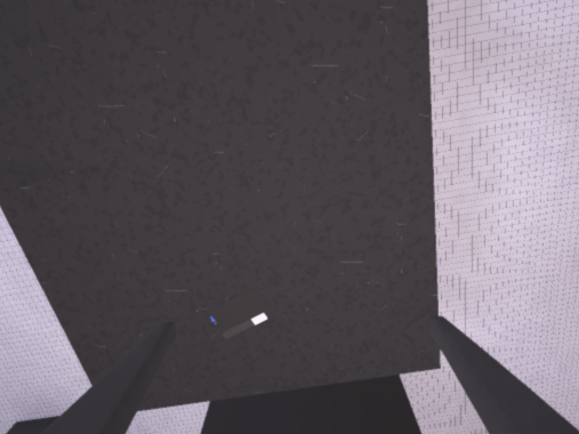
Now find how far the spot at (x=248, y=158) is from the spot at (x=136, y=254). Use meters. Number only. 0.202
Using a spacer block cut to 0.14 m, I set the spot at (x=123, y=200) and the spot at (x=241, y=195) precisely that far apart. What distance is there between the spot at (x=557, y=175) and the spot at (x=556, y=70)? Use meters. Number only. 0.34
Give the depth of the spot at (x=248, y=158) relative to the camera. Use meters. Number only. 0.36
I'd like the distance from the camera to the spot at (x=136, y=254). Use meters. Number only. 0.403
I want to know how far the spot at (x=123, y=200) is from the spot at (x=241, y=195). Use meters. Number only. 0.14
